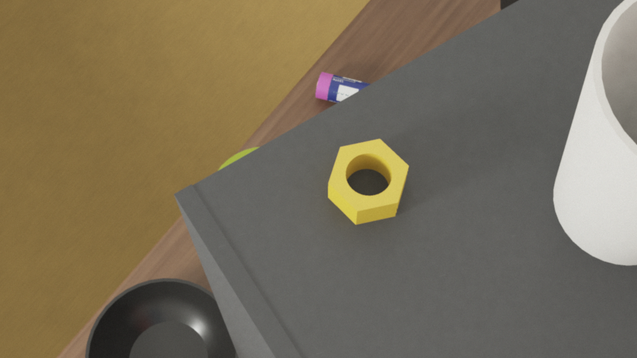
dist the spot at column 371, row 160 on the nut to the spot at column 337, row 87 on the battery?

Roughly 0.467 meters

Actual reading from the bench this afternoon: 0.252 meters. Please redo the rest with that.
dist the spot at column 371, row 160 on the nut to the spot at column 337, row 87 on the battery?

0.252 meters

